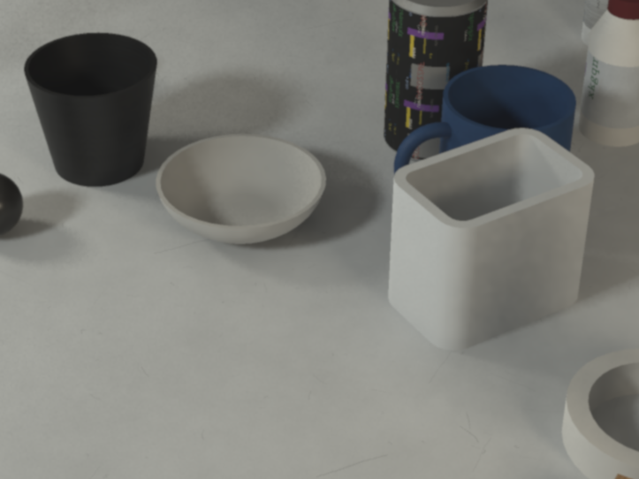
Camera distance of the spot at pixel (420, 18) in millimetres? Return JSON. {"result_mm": 1000}
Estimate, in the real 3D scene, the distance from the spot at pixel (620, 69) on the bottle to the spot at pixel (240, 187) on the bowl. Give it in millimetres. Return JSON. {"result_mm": 274}
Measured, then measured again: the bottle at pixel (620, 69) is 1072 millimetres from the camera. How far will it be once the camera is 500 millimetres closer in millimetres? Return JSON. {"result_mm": 572}
